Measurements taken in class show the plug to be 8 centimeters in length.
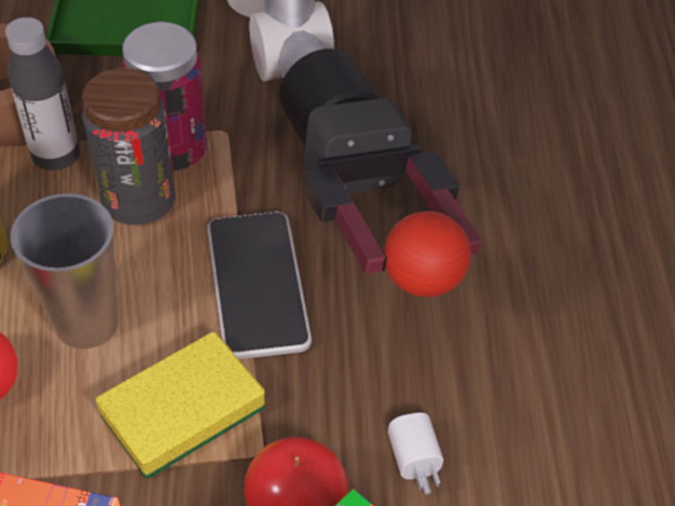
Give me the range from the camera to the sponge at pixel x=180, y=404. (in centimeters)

104.2 centimetres

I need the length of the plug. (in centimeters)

8 centimetres

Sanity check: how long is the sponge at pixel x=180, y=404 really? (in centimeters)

14.9 centimetres

